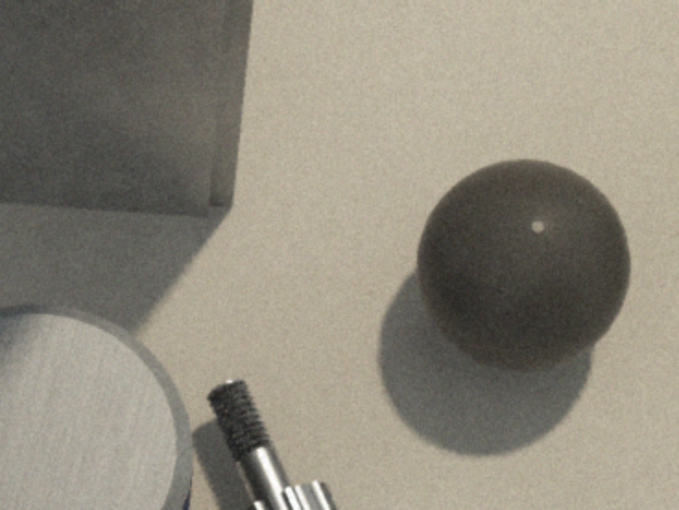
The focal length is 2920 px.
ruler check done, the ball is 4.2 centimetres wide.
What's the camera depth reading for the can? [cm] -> 51.5 centimeters.
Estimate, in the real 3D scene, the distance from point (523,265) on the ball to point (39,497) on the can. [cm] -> 11.9 centimeters.
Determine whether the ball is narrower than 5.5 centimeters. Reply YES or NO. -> YES.
